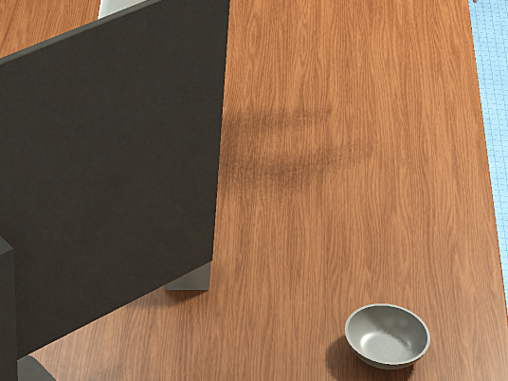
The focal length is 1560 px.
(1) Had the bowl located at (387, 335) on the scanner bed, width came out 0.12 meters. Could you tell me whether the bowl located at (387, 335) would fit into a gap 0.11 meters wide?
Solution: No
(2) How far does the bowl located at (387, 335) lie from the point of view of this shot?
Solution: ~2.3 meters
